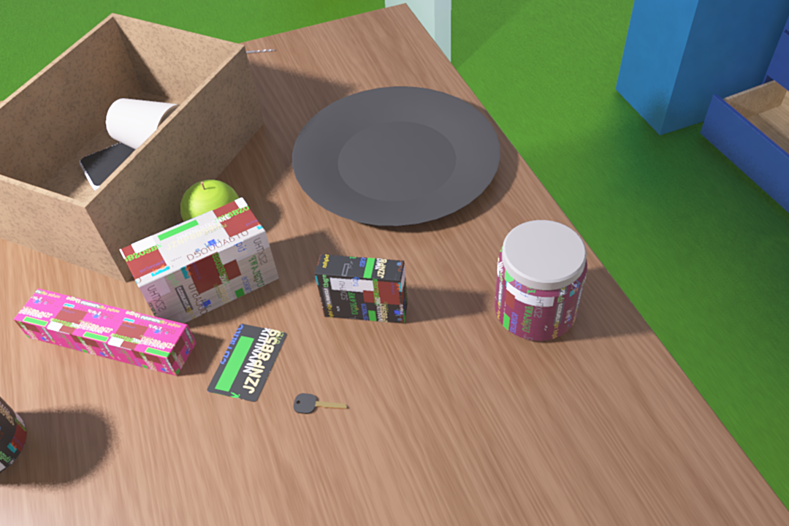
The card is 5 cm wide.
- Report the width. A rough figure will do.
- The stated value is 5 cm.
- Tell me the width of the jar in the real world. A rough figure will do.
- 8 cm wide.
